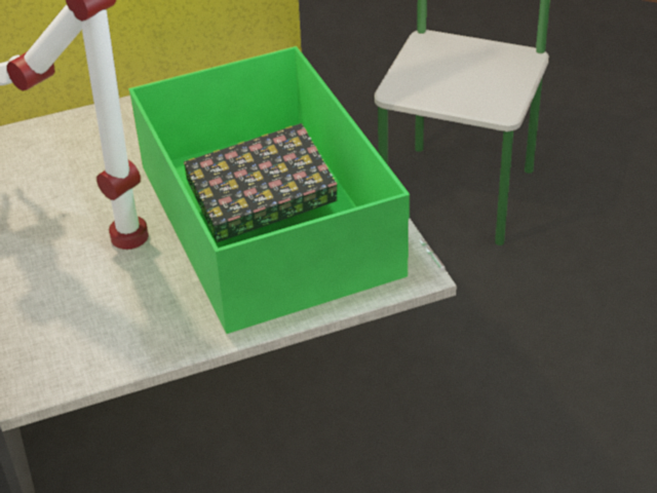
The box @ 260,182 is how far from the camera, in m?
2.5 m.
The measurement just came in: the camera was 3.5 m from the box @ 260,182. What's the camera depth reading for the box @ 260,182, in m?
3.5 m.
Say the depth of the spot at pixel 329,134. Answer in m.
3.7 m.
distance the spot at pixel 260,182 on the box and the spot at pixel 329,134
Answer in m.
0.3 m.
